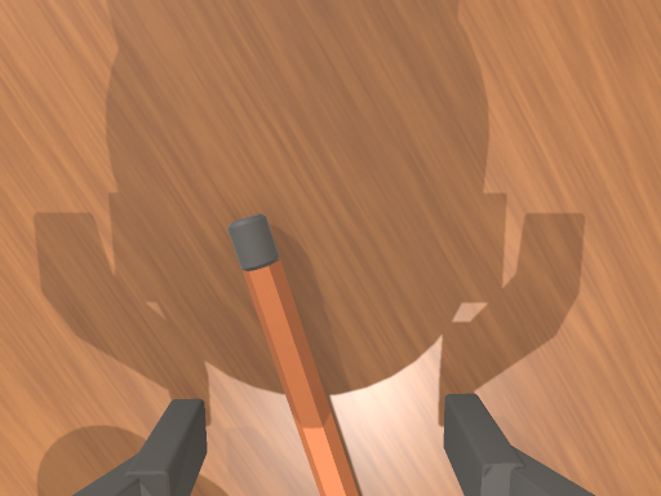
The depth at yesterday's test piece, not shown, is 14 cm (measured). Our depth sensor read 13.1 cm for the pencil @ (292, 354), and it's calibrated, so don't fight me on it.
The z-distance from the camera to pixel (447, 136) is 13.1 cm.
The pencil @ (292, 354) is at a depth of 13.1 cm.
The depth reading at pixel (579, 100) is 12.9 cm.
